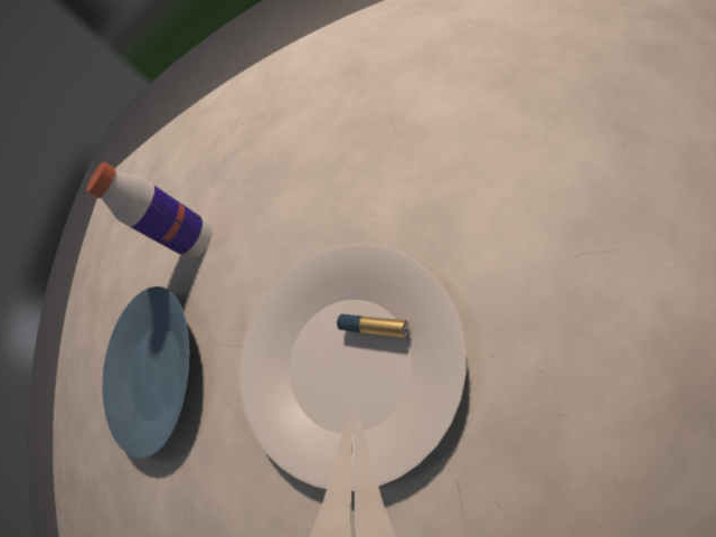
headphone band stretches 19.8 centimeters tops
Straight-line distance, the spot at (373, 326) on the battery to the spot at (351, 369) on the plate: 3.4 centimeters.
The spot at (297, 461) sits 19.2 centimeters from the camera.
